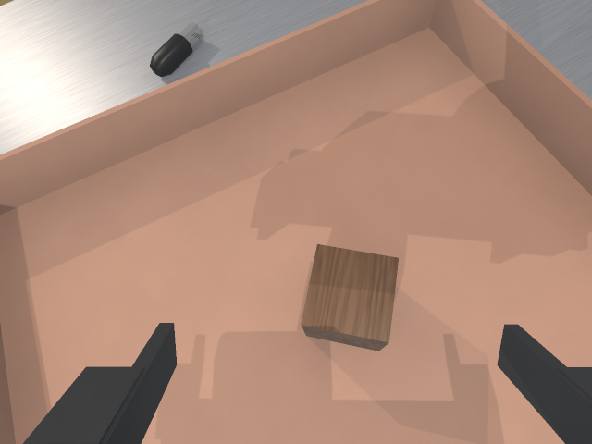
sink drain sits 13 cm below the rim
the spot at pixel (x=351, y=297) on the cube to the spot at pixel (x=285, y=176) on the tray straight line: 9 cm
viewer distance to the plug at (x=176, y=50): 25 cm
